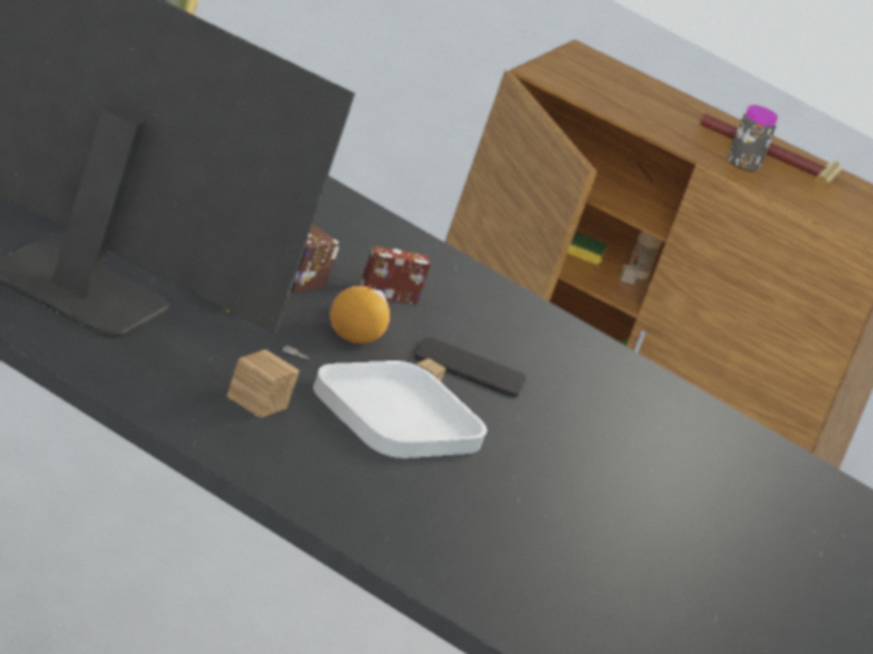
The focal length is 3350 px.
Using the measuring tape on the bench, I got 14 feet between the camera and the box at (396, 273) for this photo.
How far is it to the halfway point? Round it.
7 feet
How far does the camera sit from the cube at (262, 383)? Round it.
13 feet
